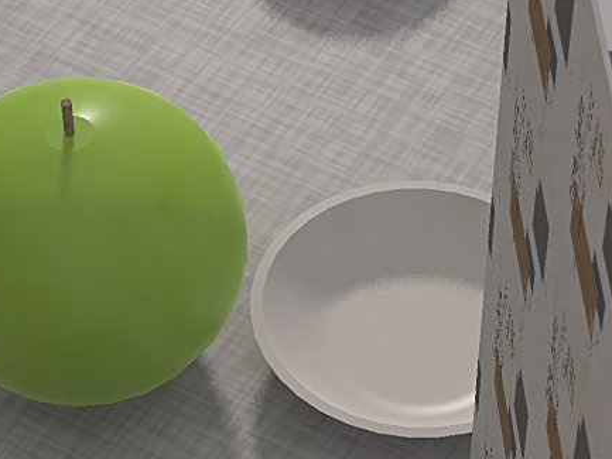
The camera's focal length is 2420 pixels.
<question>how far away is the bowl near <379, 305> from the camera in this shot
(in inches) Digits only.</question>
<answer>25</answer>
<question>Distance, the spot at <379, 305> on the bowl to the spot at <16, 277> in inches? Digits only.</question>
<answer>4</answer>
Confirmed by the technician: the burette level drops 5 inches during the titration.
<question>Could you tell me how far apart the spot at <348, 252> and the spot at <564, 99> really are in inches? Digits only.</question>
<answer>9</answer>
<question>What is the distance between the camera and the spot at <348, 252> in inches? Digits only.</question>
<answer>25</answer>
